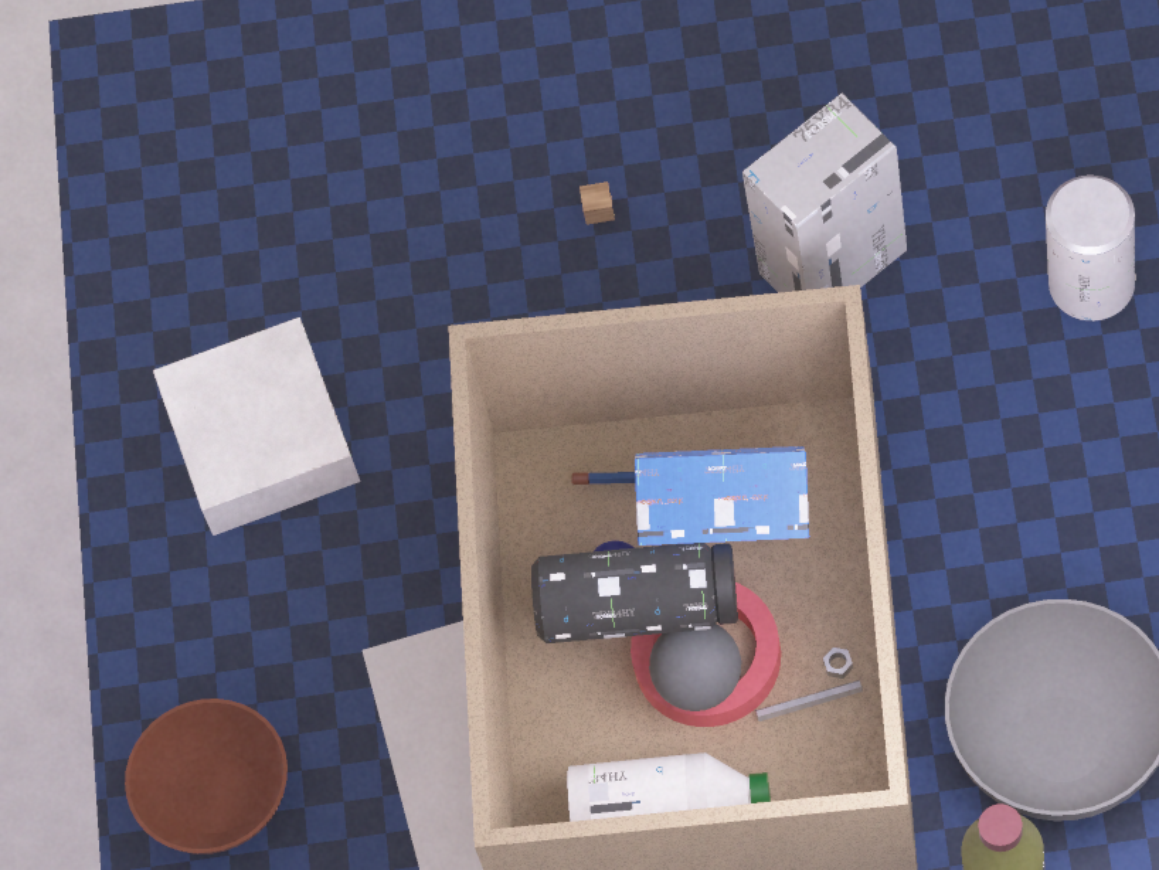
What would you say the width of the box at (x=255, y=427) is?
0.12 m

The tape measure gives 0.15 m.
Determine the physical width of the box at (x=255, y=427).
0.15 m

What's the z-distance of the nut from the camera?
4.56 m

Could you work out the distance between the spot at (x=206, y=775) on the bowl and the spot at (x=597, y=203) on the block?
0.69 m

